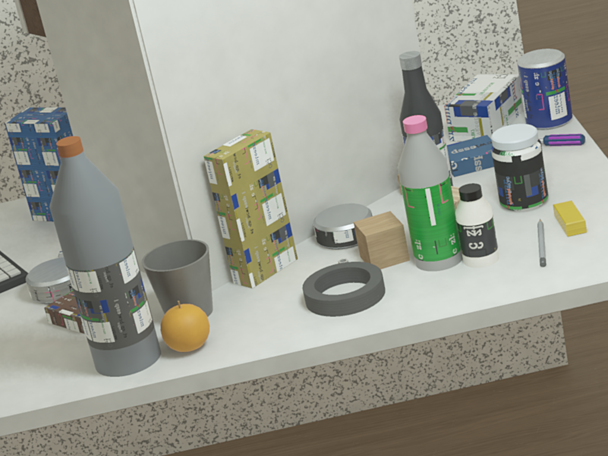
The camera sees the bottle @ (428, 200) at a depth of 209 cm.
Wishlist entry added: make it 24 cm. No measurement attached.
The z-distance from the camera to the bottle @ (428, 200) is 209 cm.
